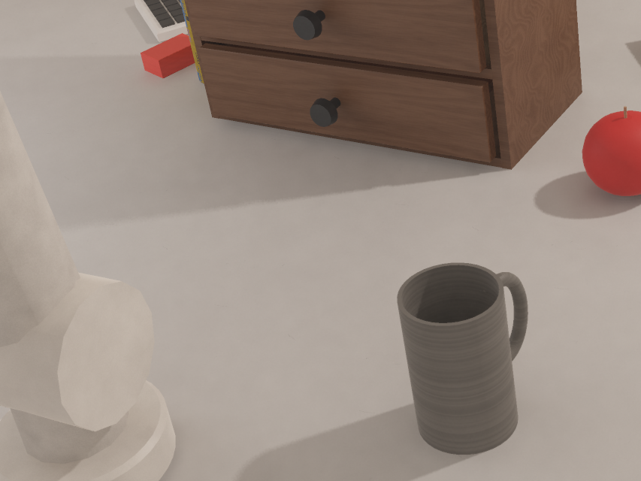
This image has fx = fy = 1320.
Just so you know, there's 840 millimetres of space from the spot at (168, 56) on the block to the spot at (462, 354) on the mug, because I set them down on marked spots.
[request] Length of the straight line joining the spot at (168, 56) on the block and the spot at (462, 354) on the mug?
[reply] It comes to 840 millimetres.
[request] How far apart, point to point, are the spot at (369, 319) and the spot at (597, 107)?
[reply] I get 420 millimetres.
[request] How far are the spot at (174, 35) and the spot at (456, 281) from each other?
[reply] Straight line: 880 millimetres.
